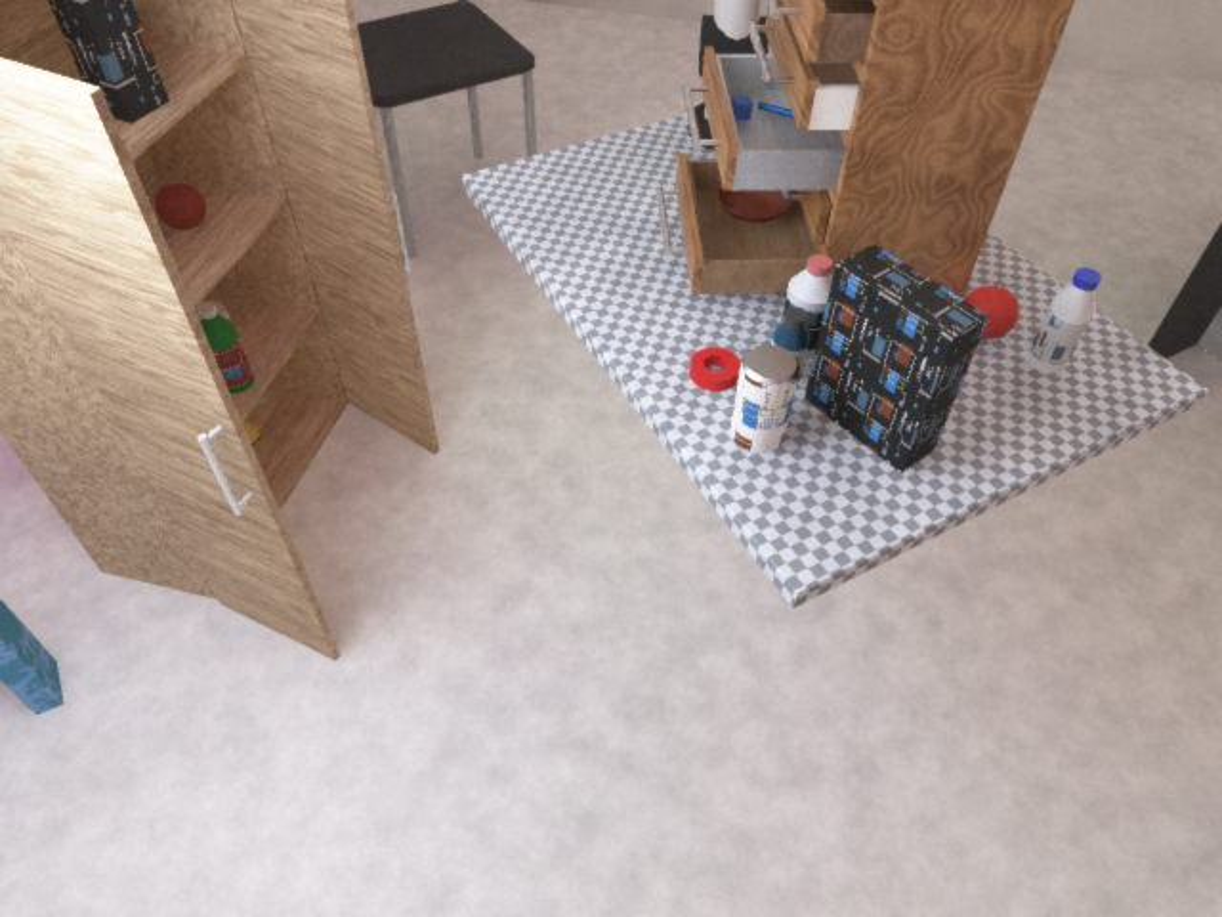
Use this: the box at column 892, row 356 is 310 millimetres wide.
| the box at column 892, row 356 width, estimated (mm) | 310 |
